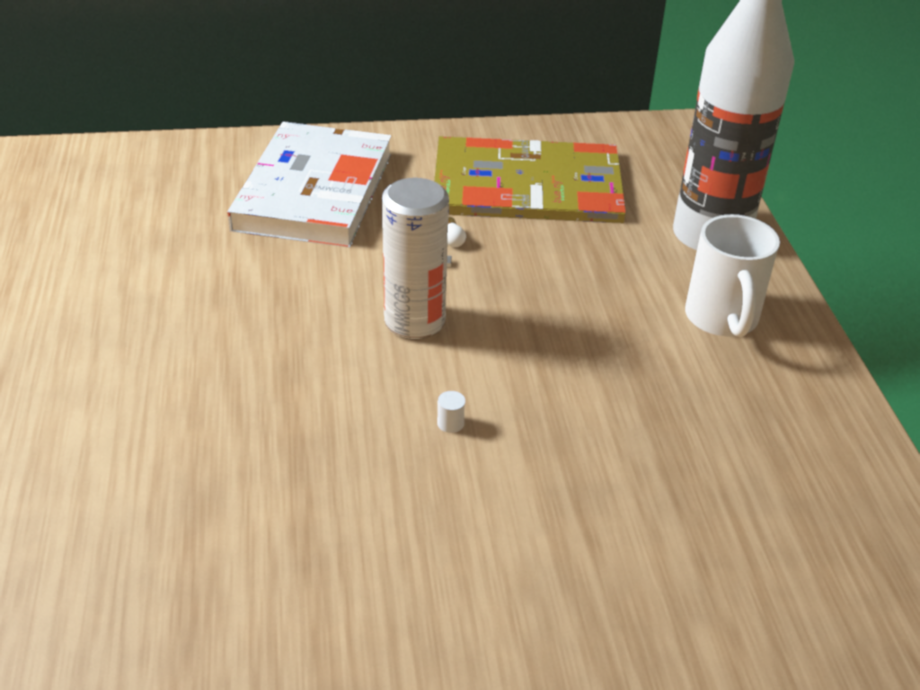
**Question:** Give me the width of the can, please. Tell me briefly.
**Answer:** It's about 51 mm across.

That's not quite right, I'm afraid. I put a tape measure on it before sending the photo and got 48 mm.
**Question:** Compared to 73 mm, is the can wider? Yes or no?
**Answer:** No

